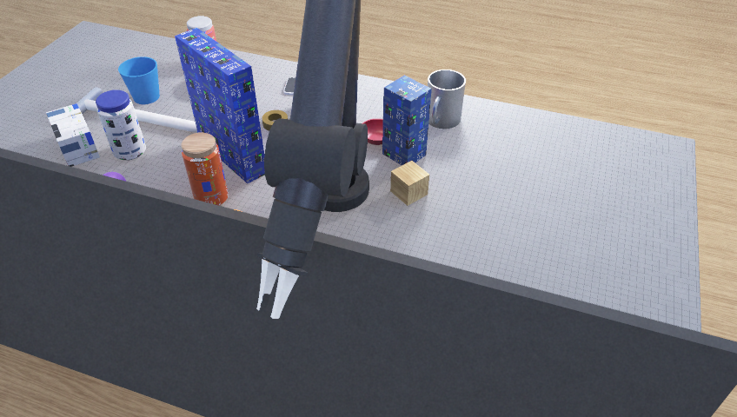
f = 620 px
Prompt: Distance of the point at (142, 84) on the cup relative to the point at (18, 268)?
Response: around 51cm

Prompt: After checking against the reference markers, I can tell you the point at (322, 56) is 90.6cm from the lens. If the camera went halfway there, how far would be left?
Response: 45.3cm

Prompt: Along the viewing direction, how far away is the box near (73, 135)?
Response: around 132.2cm

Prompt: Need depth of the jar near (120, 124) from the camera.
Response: around 130.3cm

